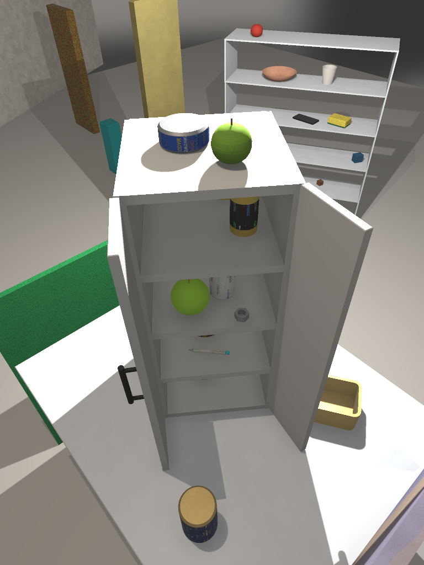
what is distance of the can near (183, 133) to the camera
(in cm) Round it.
65 cm.
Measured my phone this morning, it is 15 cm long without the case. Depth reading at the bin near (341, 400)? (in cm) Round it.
106 cm.
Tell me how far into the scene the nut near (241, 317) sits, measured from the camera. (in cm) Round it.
82 cm.
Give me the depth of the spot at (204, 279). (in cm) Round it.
92 cm.
